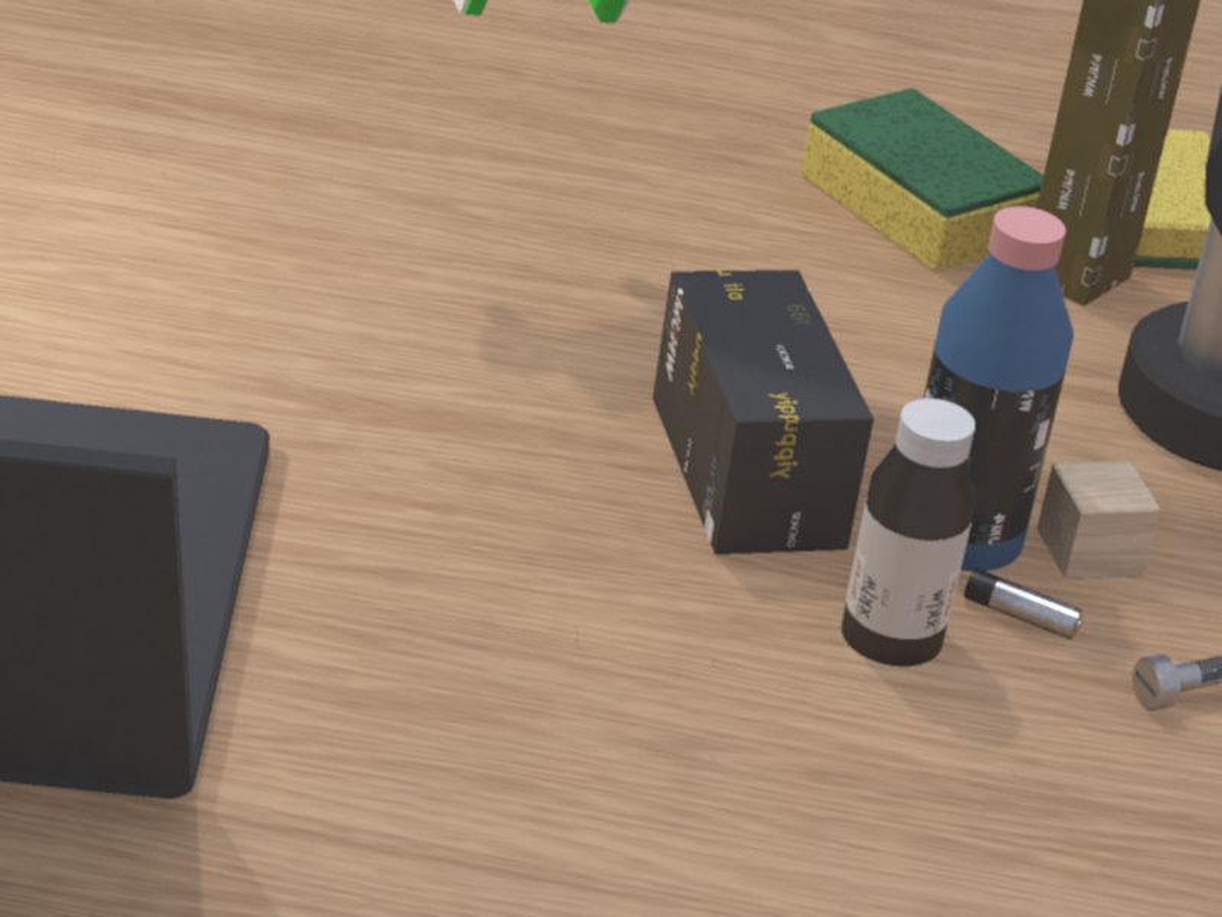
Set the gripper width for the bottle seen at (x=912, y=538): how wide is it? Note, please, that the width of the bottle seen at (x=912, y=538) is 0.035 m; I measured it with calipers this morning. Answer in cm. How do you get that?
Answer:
Physical span = 3.5 cm (your figure)
Answer: 3.5 cm
